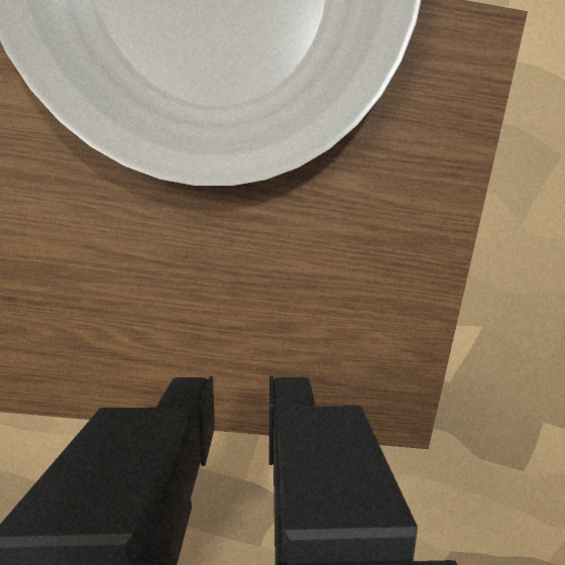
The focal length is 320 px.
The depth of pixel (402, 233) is 18.1 centimetres.
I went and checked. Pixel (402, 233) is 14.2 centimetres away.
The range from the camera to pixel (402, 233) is 14.2 centimetres.
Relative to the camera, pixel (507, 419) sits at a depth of 16.1 centimetres.
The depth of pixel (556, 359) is 15.7 centimetres.
